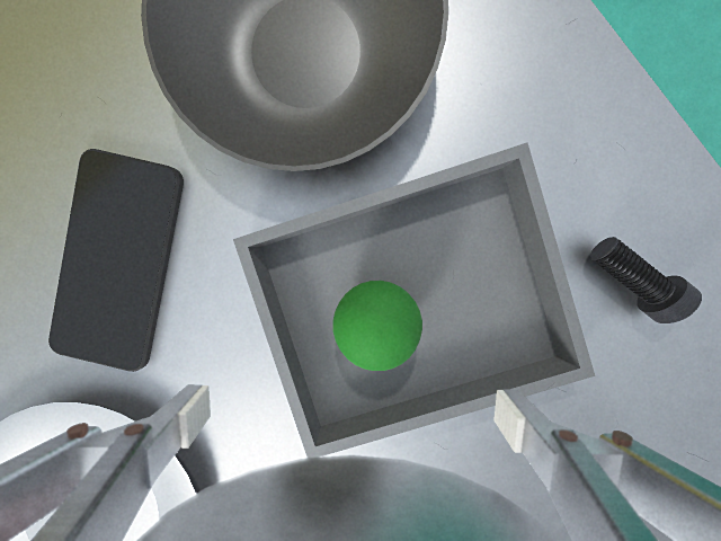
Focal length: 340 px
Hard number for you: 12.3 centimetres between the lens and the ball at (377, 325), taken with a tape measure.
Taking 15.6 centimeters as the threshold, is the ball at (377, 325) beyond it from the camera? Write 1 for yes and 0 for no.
0
